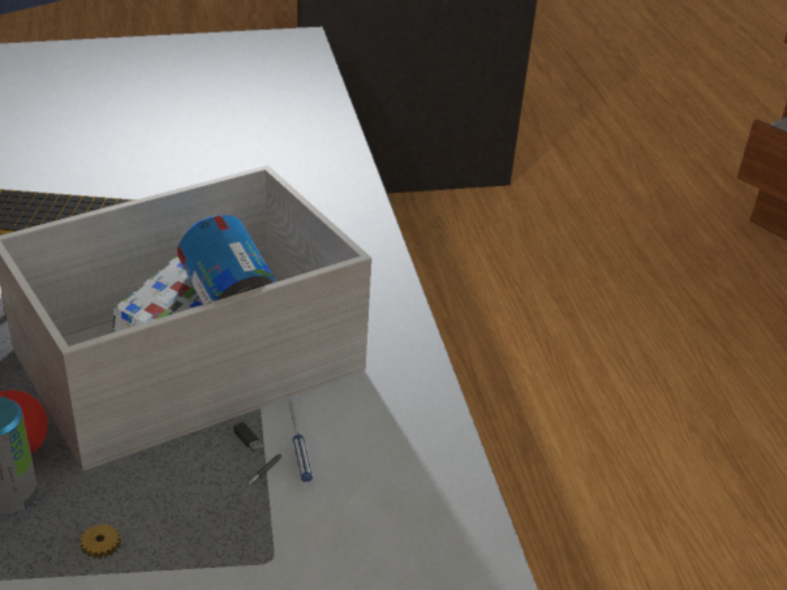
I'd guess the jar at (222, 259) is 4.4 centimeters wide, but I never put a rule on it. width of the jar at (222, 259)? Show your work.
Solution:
Depth ≈ 125.3 cm
Edge pixels: (189, 278), (253, 243)
Apparent size = √((253 − 189)² + (278 − 243)²) = 73 px
Focal length ≈ 1080 px
Real size = depth × apparent size / focal length = 125.3 × 73 / 1080 = 8.5 cm
